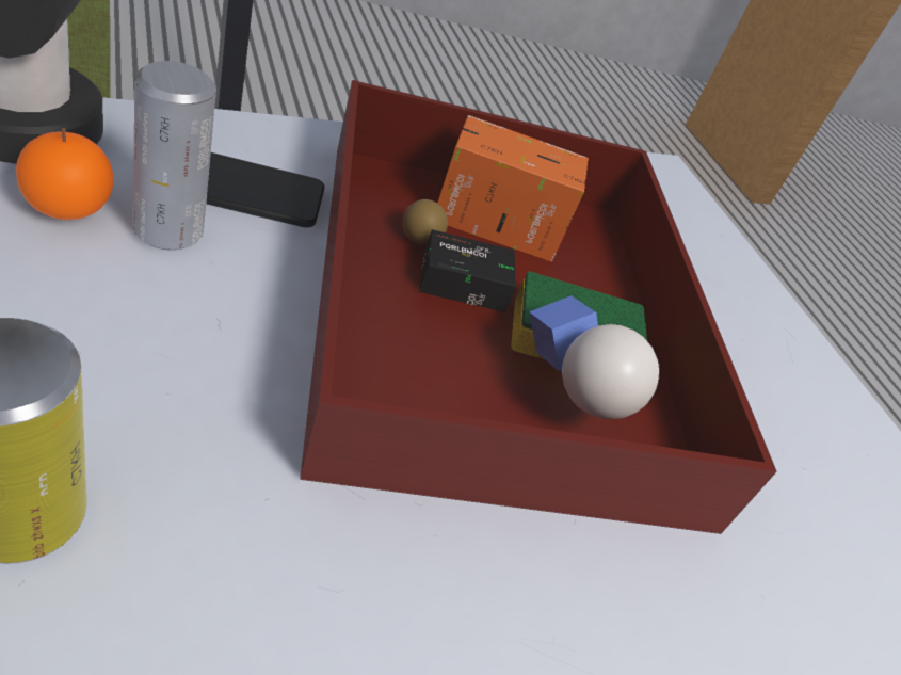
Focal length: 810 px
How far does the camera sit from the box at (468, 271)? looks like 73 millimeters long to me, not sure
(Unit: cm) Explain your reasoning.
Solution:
Physical size ≈ 7.8 cm
Opposite edges: (423, 260), (515, 283)
Size in the image = √((515 − 423)² + (283 − 260)²) = 95 px
Distance = focal length × physical size / size in the image = 810 × 7.8 / 95 = 66.5 cm
